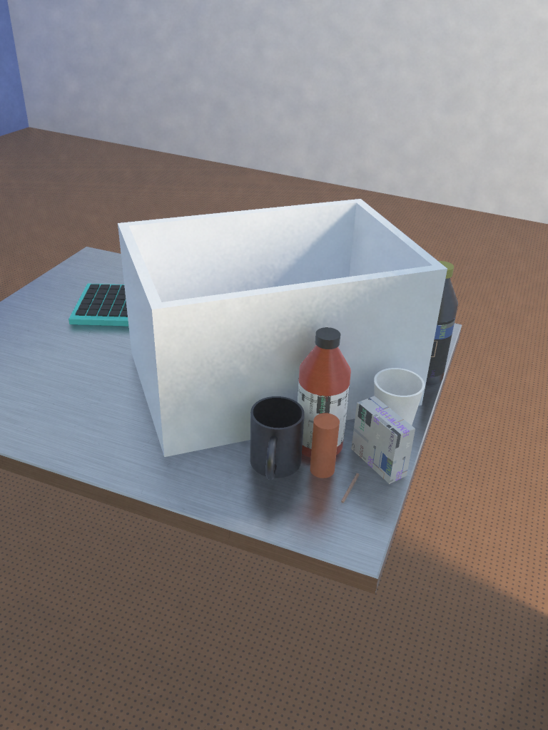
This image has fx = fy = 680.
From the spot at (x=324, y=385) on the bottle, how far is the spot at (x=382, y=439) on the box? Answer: ~10cm.
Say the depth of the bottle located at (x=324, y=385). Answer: ~82cm.
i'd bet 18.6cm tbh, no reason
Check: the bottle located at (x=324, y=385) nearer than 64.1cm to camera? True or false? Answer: False.
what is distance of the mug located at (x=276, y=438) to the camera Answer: ~81.3cm.
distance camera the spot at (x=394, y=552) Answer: ~163.6cm.
